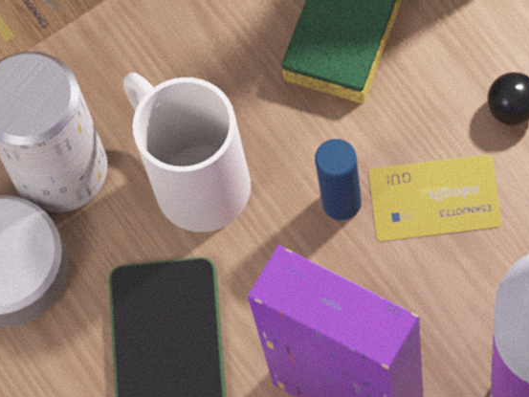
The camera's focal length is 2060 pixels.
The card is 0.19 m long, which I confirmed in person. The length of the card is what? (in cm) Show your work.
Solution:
Actual span ≈ 19.0 cm (your figure)
No estimate is needed, so the answer is 19.0 cm.
